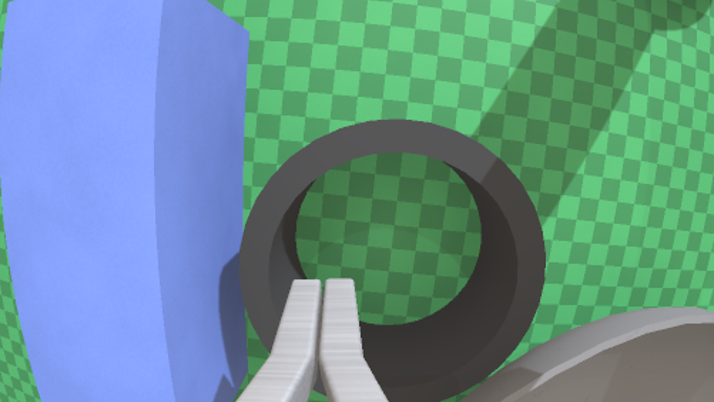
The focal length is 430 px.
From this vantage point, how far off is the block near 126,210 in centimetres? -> 10 cm.
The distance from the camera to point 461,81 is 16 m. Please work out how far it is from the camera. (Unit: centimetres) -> It looks closer to 16 cm, so I'd double-check that 16 m.
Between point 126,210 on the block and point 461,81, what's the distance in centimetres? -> 13 cm.
